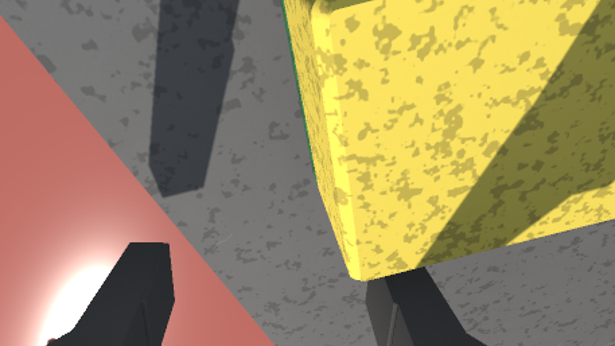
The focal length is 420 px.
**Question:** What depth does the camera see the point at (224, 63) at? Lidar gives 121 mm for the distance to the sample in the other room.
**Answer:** 95 mm

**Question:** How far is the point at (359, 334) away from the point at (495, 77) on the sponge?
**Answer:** 141 mm

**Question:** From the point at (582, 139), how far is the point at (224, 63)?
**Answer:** 72 mm

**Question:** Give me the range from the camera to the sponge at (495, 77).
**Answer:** 65 mm

